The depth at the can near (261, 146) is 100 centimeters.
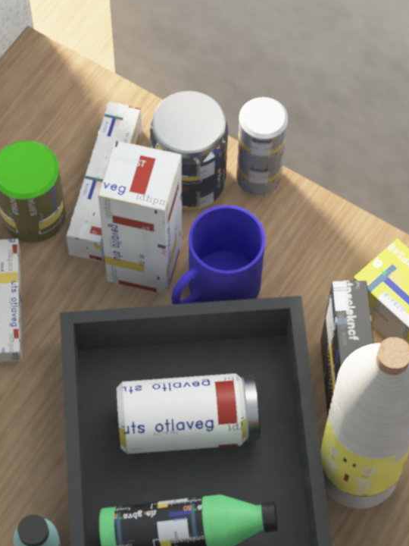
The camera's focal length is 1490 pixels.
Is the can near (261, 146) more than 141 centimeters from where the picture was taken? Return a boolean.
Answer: False
